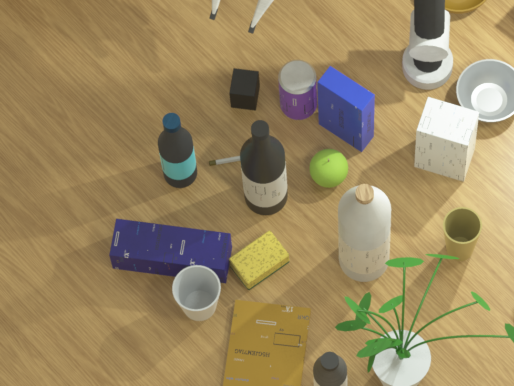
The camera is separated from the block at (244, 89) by 4.37 m.
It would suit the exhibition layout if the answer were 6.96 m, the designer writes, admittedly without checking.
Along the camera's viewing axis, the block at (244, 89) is 4.37 m out.
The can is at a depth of 4.31 m.
